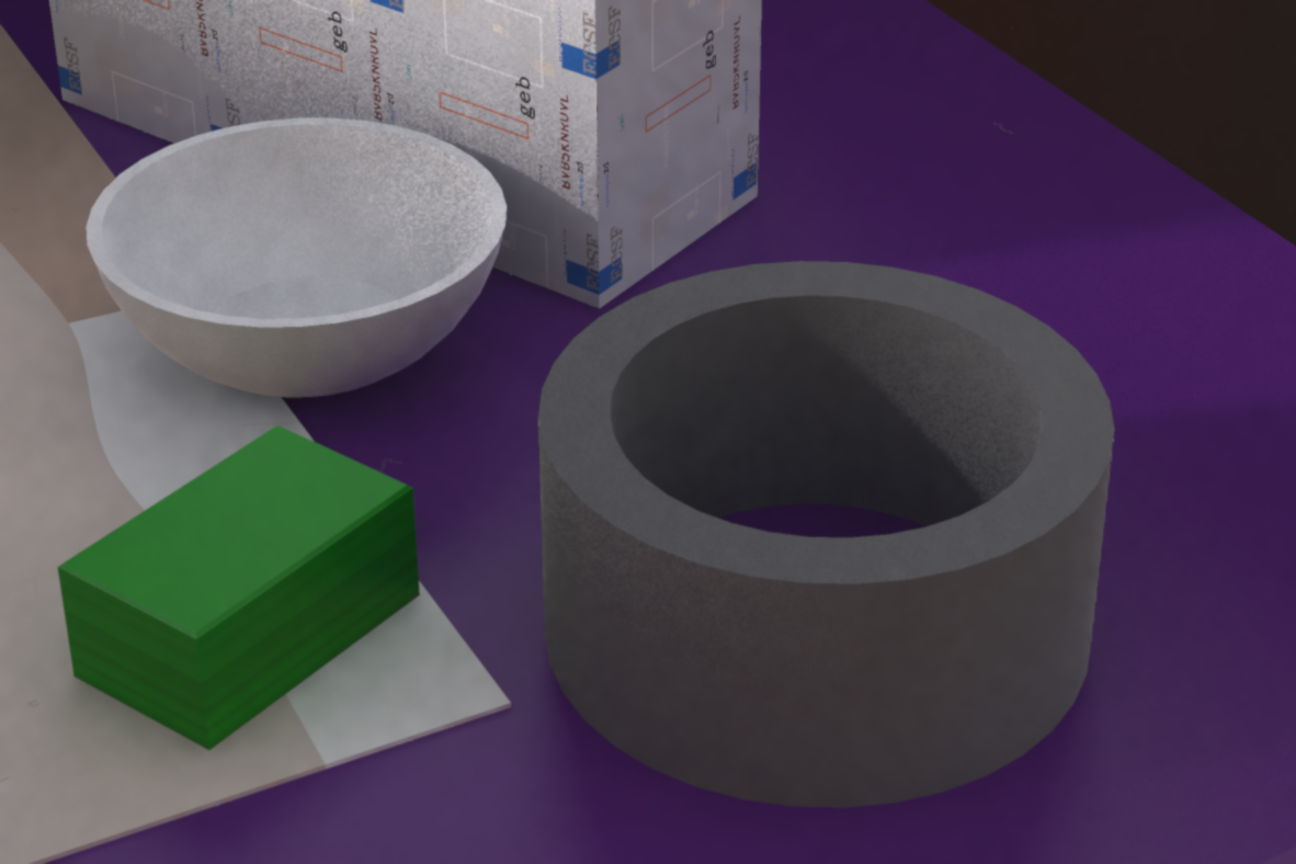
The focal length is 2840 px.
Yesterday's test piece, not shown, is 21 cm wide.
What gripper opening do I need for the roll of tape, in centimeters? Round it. About 10 cm across.
